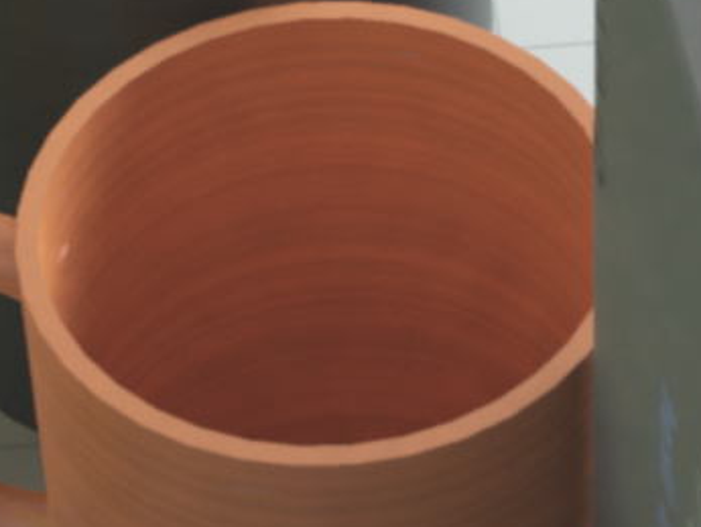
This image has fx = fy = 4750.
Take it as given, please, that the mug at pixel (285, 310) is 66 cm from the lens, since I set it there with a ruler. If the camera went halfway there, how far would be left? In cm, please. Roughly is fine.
33 cm
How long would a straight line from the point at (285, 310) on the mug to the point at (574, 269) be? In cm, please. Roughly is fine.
5 cm
